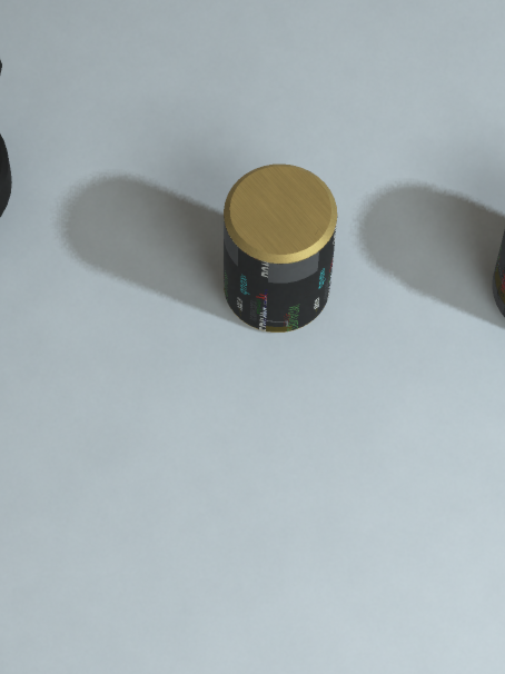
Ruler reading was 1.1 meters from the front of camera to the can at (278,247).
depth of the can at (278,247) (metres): 1.1
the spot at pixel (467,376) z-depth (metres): 1.17
